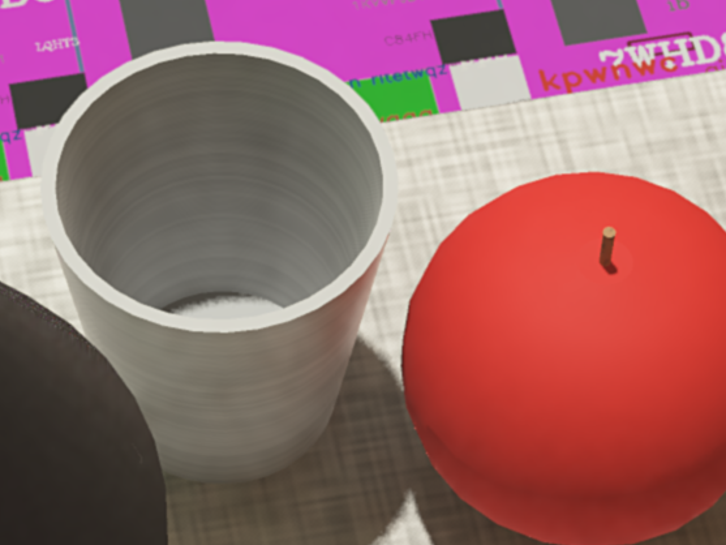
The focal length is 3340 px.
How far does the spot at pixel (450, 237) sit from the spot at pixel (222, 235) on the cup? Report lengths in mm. 63 millimetres
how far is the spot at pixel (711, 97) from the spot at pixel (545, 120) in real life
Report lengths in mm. 40 millimetres
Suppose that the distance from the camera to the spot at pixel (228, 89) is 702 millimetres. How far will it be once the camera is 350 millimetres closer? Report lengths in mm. 352 millimetres
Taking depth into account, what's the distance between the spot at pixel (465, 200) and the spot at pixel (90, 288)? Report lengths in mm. 135 millimetres
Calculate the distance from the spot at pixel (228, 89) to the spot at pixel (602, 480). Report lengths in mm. 115 millimetres
